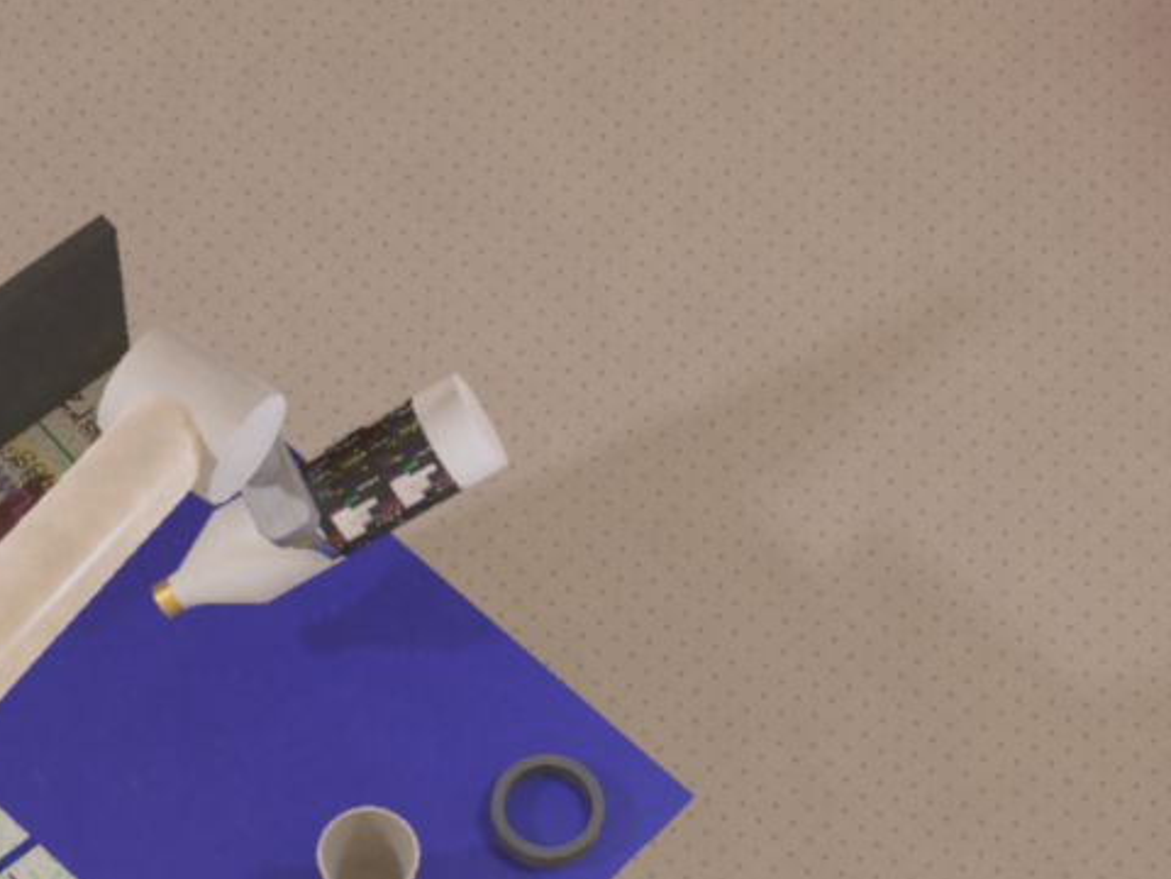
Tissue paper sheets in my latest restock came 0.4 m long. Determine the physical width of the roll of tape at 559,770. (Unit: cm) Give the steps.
Distance from the camera ≈ 357.7 cm
Edge pixels: (491, 811), (603, 811)
Size in the image = 603 - 491 = 112 px
Focal length ≈ 4230 px
Actual size = distance from the camera · size in the image / focal length = 357.7 · 112 / 4230 = 9.5 cm
